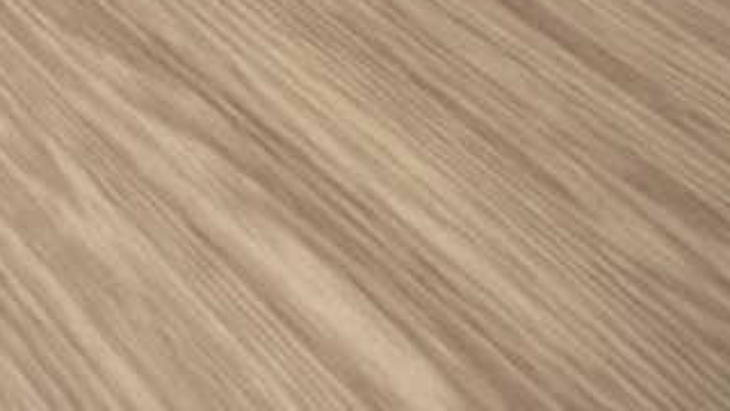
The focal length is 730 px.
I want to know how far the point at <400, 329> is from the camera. 0.207 meters
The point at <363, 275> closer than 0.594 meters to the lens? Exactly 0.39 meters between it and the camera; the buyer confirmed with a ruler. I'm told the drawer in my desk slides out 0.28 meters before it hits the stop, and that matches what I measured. yes
